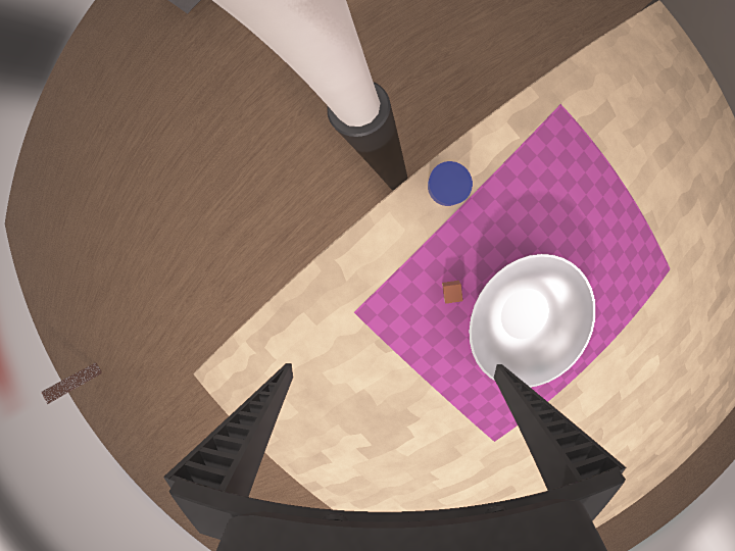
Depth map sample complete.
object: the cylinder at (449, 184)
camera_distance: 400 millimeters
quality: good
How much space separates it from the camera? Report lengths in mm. 400 millimeters
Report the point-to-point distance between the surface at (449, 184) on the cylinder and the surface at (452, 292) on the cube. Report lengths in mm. about 165 millimeters
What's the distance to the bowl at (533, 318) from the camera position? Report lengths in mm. about 461 millimeters
